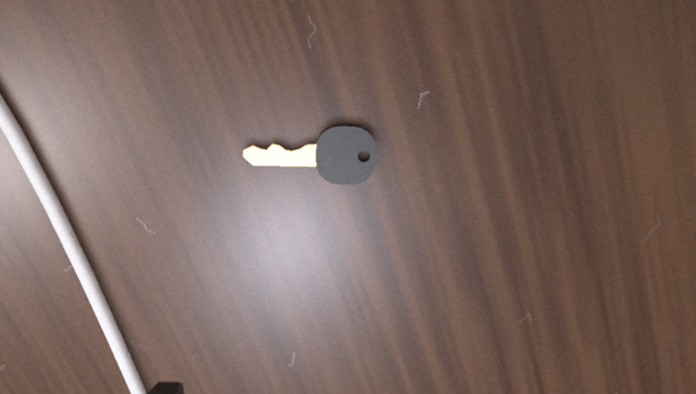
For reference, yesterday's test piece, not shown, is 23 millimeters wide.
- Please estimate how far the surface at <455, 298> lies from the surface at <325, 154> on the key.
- approx. 73 millimeters
